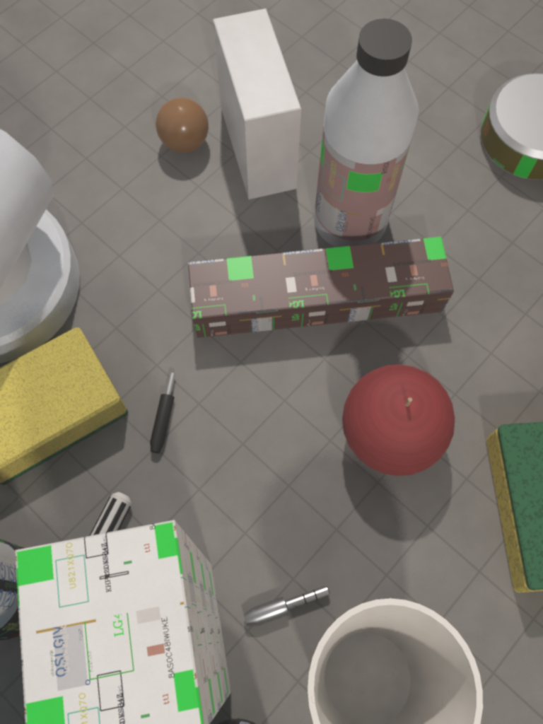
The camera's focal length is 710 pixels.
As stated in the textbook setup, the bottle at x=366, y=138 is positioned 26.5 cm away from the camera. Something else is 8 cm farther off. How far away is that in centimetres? That would be 34.5 cm.
